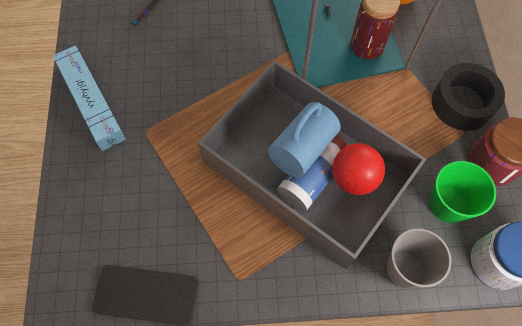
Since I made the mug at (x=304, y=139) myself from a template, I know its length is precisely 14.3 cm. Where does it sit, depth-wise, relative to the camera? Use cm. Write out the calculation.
True size = 14.3 cm (given)
Endpoints: (280, 168), (330, 110)
Size in pixels = sqrt((330 - 280)^2 + (168 - 110)^2) = 77 px
Focal length ≈ 500 px
Depth = focal length * true size / size in pixels = 500 * 14.3 / 77 = 92.9 cm
